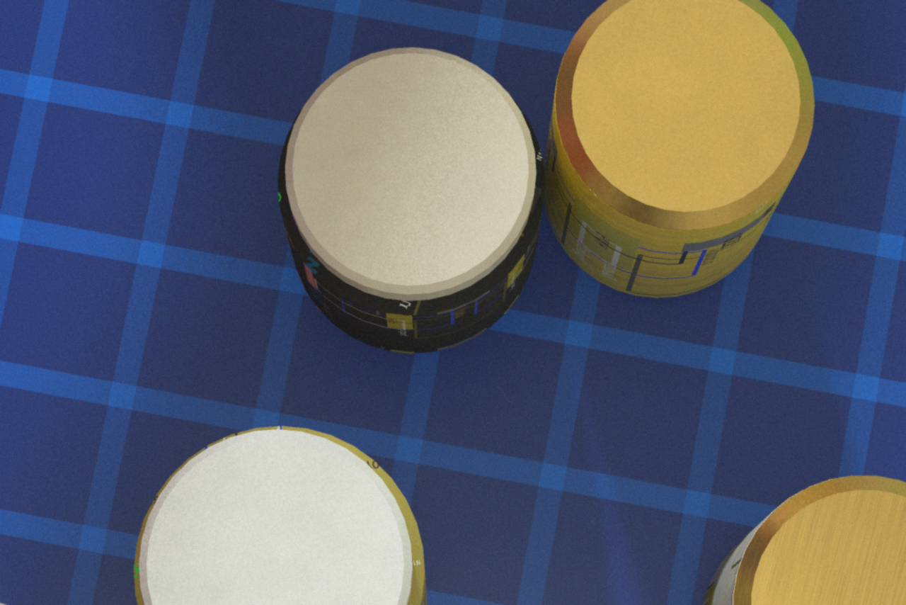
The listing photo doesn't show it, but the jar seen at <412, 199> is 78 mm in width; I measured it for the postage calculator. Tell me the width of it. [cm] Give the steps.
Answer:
Real size ~ 7.8 cm (your figure)
Answer: 7.8 cm
